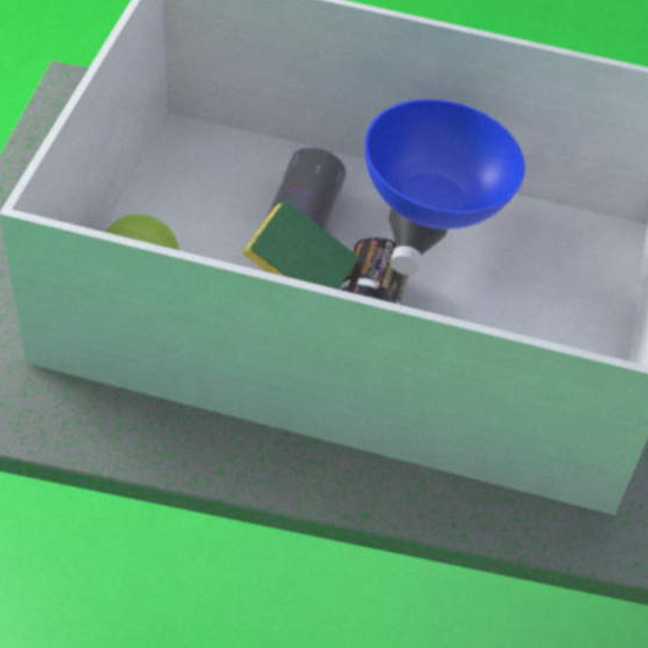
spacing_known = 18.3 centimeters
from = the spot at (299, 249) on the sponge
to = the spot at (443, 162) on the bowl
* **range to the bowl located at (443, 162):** 137.7 centimeters
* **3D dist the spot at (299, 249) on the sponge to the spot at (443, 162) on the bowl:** 18.3 centimeters
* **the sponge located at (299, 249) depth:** 133.3 centimeters
